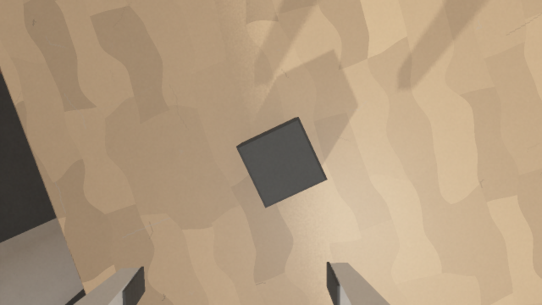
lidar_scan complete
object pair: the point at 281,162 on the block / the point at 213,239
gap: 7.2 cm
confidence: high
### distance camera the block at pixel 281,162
about 16.9 cm

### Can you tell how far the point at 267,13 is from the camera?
about 19.5 cm

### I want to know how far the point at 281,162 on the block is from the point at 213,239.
7.2 cm

